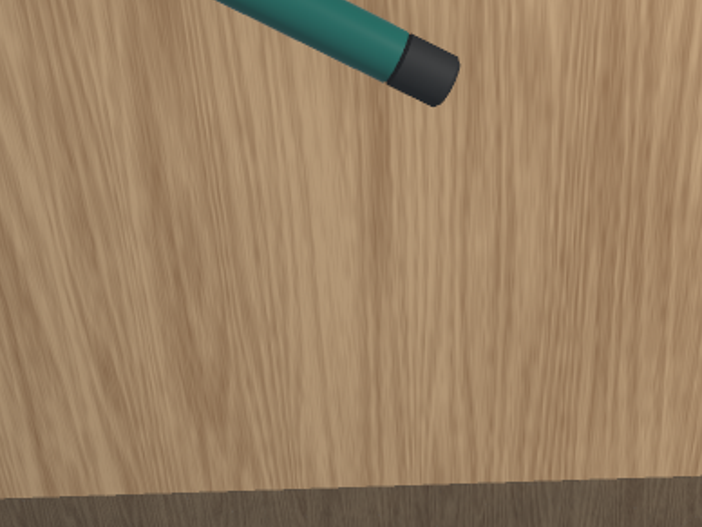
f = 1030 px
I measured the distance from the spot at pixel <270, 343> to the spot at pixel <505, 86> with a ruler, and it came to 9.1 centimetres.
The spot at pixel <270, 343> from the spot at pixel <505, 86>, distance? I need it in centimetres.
The stated value is 9.1 centimetres.
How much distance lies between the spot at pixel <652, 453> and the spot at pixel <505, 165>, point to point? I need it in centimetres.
Straight line: 9.9 centimetres.
